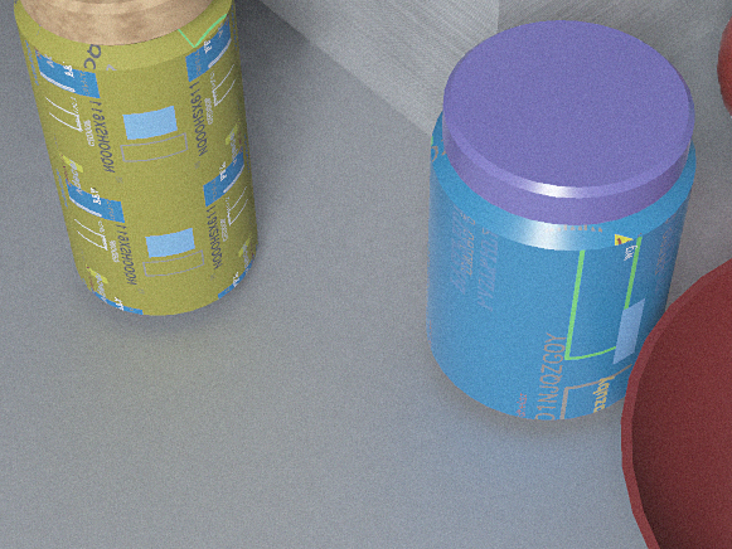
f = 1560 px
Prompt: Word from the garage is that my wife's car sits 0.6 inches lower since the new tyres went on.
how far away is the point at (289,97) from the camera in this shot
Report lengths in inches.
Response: 23.3 inches

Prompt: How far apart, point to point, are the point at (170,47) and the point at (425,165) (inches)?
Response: 6.1 inches

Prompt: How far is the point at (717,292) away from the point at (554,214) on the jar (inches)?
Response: 3 inches

